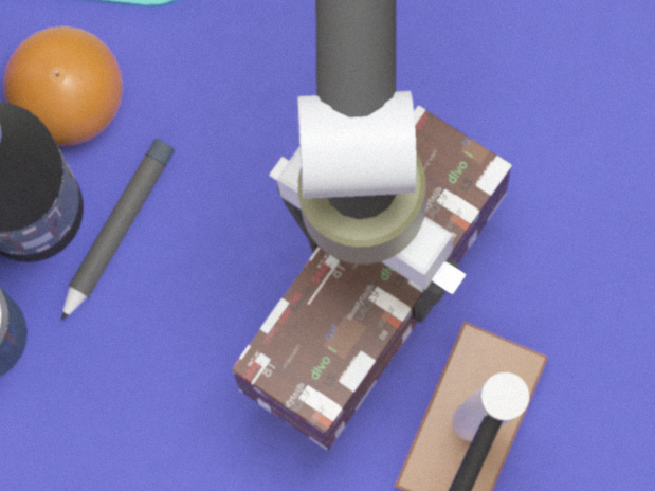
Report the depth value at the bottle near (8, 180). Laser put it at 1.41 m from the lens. 1.41 m
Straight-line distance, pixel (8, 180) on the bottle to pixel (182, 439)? ~0.28 m
